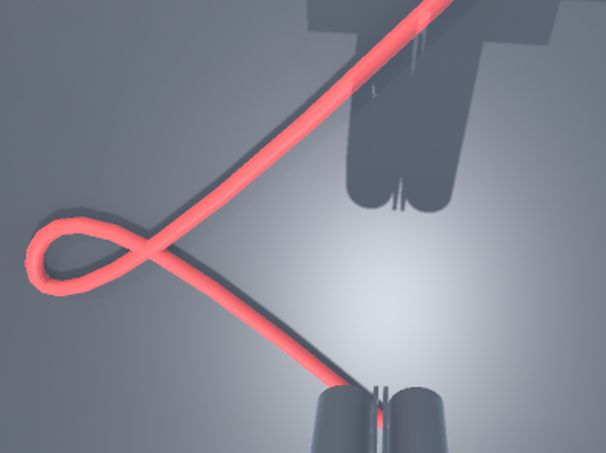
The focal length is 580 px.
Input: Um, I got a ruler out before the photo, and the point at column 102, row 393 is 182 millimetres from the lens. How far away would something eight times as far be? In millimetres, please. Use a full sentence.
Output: It works out to 1456 millimetres.
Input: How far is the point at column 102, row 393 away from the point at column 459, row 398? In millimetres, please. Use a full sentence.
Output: Going straight from the point at column 102, row 393 to the point at column 459, row 398 covers 103 millimetres.
